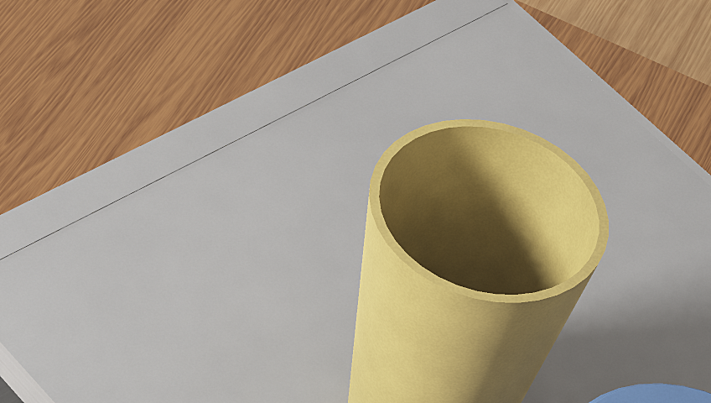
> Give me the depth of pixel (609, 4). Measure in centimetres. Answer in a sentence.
The camera is separated from pixel (609, 4) by 317.7cm.
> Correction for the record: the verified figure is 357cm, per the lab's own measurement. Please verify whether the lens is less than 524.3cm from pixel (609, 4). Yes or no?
yes
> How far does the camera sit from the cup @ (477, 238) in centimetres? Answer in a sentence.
The camera is separated from the cup @ (477, 238) by 91.1cm.
